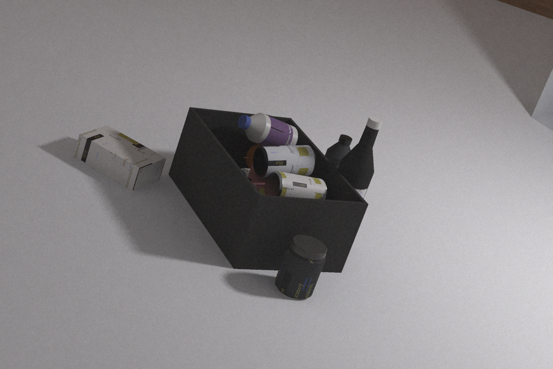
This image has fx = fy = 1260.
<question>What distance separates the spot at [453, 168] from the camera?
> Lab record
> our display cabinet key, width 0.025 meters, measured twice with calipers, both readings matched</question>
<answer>3.41 meters</answer>
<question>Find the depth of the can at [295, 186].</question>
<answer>2.62 meters</answer>
